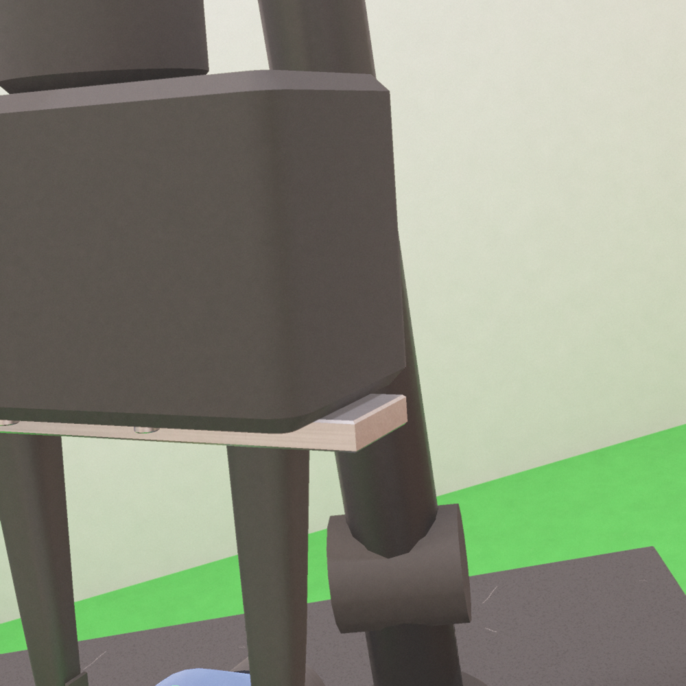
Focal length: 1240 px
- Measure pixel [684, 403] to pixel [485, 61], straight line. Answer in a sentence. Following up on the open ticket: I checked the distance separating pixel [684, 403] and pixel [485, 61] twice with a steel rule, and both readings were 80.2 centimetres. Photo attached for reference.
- The straight-line distance between pixel [684, 403] and pixel [485, 61] is 80.2 centimetres.
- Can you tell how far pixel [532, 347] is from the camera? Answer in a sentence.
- The depth of pixel [532, 347] is 230.4 centimetres.
